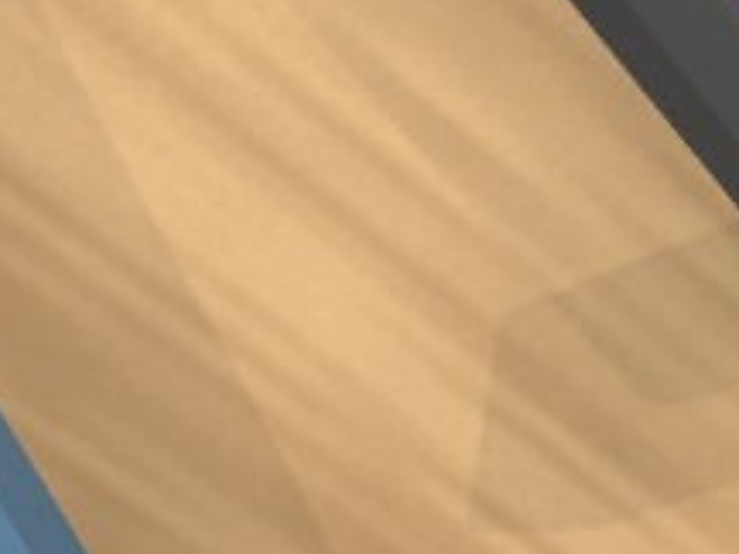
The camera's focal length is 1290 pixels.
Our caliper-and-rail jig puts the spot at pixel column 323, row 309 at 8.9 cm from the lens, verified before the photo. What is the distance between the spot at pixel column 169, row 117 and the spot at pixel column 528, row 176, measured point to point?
2.4 cm

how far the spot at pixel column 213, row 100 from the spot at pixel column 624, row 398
3.6 cm

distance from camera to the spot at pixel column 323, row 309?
8.9 cm

